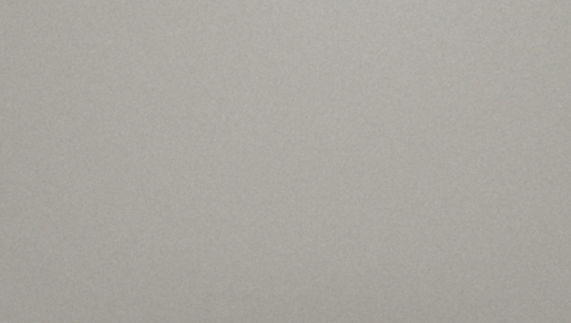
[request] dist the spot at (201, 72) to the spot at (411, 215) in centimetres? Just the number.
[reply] 4.1
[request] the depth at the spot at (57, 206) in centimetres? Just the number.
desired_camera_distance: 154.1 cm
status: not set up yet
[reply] 9.9
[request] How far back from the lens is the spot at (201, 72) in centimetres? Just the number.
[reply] 9.6
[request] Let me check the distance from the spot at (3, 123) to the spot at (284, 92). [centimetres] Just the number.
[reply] 4.8
